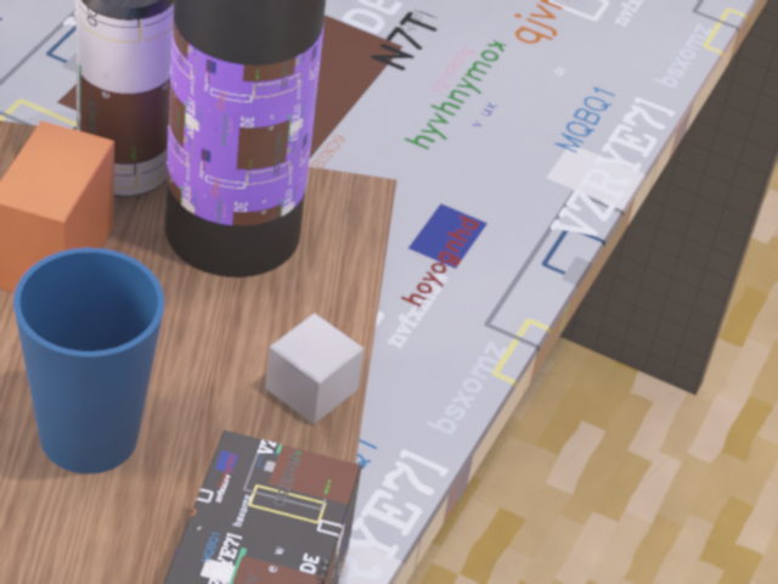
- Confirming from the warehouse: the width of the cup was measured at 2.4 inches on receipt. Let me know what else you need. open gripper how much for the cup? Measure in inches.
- 2.4 inches
